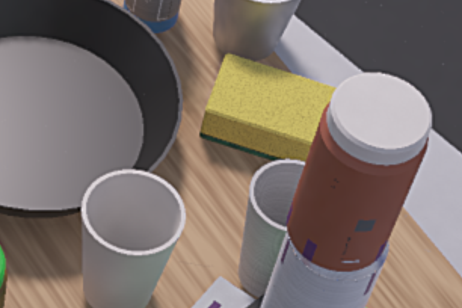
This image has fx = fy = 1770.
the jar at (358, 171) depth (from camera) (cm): 103
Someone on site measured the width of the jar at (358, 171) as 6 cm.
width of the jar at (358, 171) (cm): 6
